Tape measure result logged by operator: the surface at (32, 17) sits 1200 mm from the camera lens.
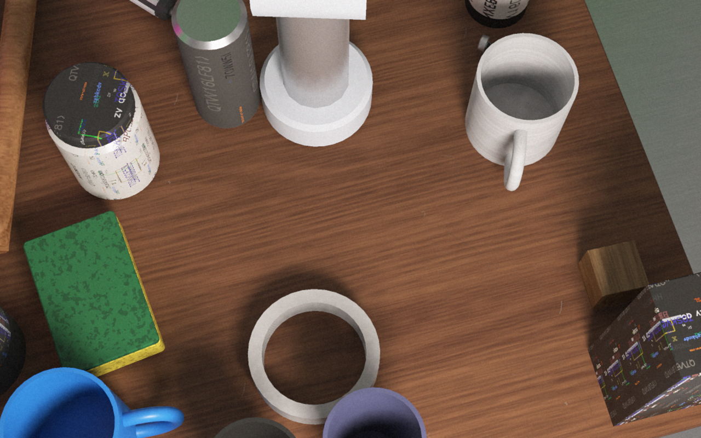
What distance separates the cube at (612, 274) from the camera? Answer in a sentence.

The depth is 1067 mm.

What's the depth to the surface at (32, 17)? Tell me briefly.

From what you told me, 1200 mm.

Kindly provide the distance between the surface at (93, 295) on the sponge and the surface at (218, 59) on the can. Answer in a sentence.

I get 271 mm.

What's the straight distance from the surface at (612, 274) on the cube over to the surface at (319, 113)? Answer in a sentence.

I get 351 mm.

